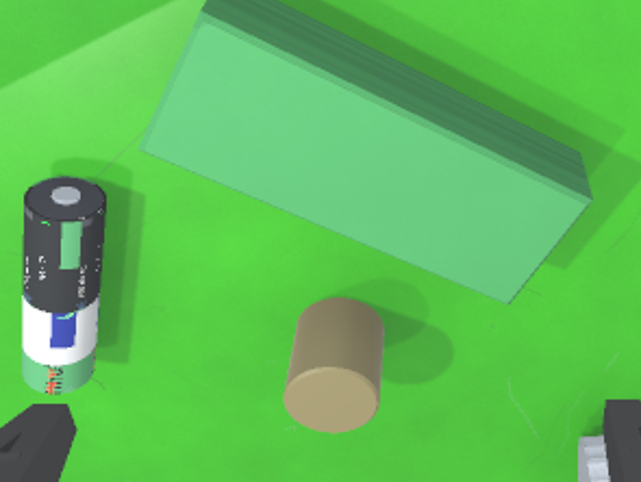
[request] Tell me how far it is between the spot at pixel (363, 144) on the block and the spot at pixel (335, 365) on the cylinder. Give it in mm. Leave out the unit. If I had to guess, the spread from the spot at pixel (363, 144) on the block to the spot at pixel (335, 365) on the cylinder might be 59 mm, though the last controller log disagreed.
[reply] 76
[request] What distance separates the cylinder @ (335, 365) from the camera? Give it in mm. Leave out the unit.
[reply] 264
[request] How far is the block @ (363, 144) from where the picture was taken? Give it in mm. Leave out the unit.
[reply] 219
